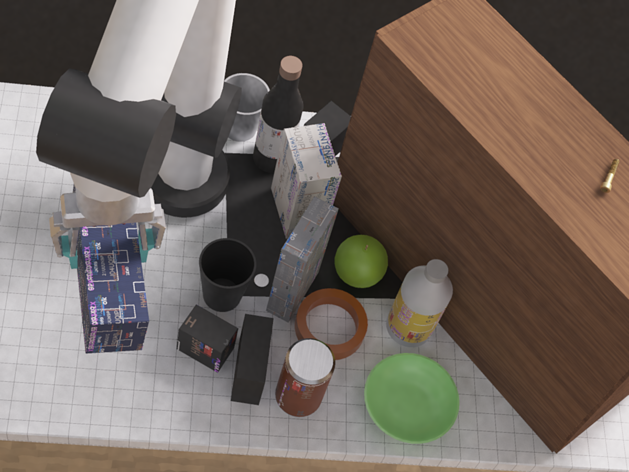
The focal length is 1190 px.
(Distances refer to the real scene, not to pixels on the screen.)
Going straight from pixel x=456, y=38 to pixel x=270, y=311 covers 0.48 metres.
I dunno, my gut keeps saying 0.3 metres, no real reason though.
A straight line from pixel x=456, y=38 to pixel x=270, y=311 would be 0.48 metres long.
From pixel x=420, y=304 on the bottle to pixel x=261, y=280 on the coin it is 0.25 metres.
